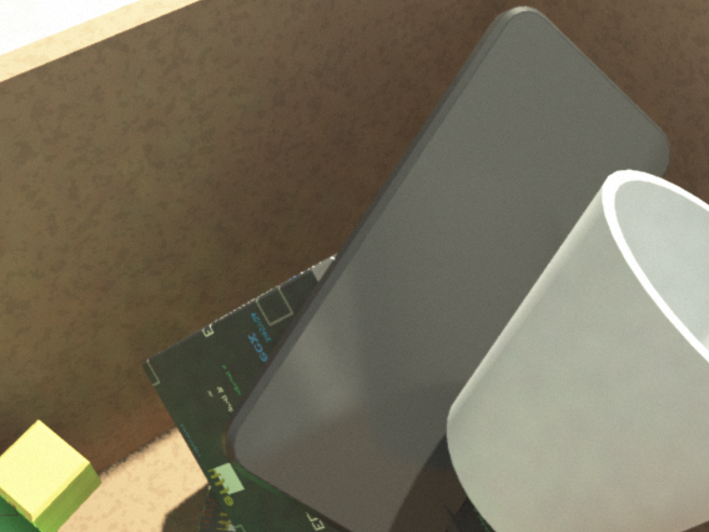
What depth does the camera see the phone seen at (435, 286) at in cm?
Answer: about 24.3 cm
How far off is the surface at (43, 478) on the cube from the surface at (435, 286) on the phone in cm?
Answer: about 14.8 cm
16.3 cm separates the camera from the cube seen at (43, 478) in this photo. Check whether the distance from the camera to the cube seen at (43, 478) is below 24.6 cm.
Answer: yes
